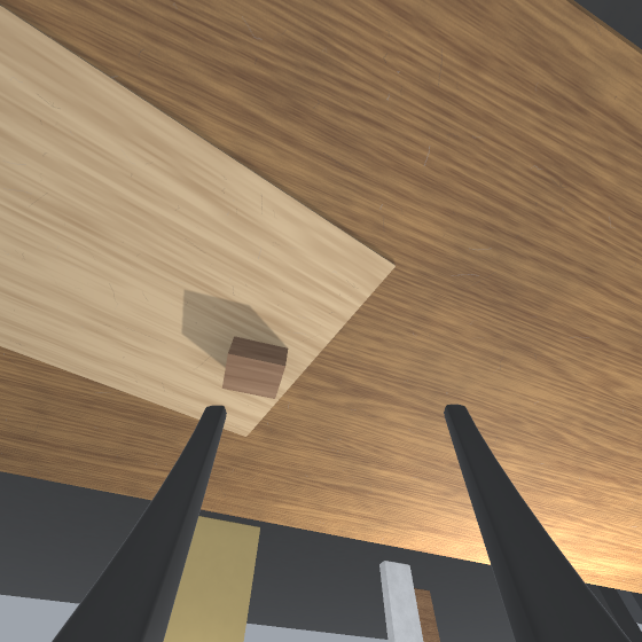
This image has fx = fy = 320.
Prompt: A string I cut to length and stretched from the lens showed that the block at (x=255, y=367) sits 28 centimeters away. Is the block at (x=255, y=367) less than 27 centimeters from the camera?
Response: no

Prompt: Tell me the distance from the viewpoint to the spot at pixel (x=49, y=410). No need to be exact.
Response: 36 centimeters

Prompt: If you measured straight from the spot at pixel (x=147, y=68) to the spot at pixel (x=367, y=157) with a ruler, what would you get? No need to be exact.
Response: 13 centimeters

